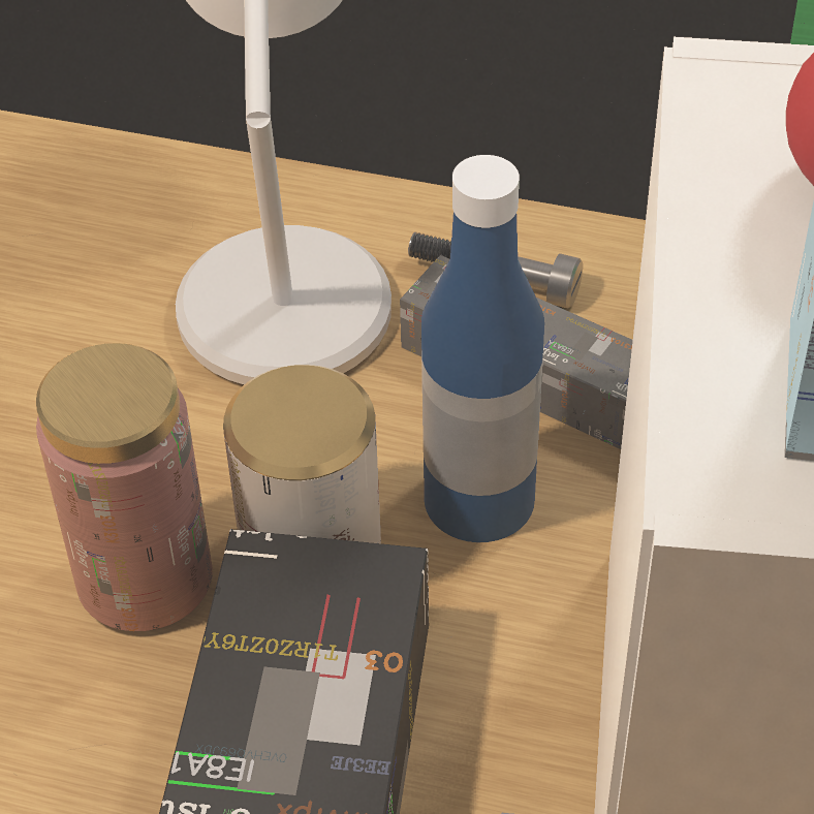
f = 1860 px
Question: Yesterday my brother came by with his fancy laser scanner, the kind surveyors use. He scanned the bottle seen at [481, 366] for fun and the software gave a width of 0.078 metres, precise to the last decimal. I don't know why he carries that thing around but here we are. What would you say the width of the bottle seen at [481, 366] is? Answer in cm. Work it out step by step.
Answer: Real size ≈ 7.8 cm (from the question)
So the width is 7.8 cm.
